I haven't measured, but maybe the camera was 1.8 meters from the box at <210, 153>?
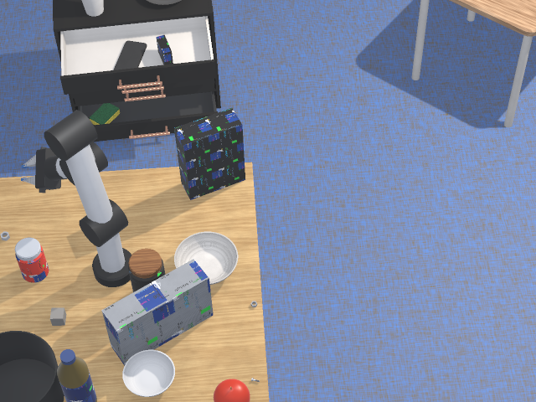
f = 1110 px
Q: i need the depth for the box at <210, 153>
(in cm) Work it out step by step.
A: True size: about 16.2 cm
Endpoints: (179, 165), (243, 142)
Apparent size = sqrt((243 - 179)^2 + (165 - 142)^2) = 68 px
Distance from the camera = focal length * true size / apparent size = 1110 * 16.2 / 68 = 264.4 cm
